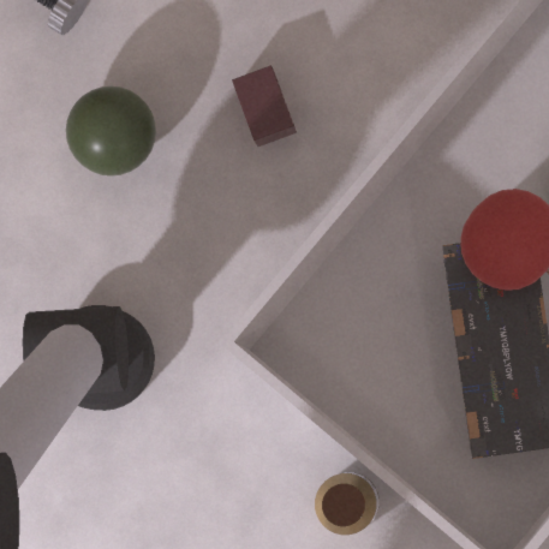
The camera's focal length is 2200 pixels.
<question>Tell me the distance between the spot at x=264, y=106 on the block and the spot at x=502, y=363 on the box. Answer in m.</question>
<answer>0.26</answer>
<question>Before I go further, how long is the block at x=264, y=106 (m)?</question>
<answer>0.05</answer>
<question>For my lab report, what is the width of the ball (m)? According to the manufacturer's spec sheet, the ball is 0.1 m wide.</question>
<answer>0.1</answer>
